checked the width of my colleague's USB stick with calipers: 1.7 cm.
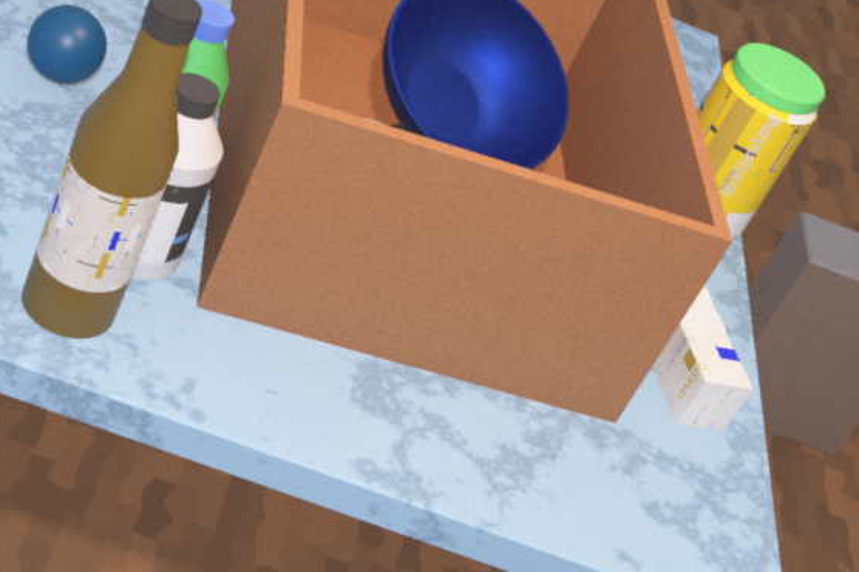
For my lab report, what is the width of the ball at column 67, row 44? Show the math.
Depth ≈ 123.1 cm
Opposite edges: (28, 44), (105, 44)
Apparent size = 105 - 28 = 77 px
Focal length ≈ 1740 px
True size = depth * apparent size / focal length = 123.1 * 77 / 1740 = 5.4 cm
